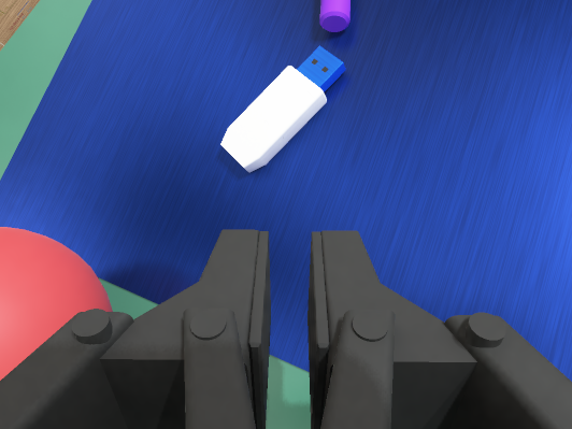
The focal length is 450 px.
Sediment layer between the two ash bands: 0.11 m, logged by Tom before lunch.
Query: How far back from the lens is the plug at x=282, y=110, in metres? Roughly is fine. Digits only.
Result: 0.15
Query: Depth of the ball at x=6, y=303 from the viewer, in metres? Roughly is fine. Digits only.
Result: 0.11
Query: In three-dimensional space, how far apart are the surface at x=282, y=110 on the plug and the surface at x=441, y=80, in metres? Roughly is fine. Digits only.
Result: 0.05
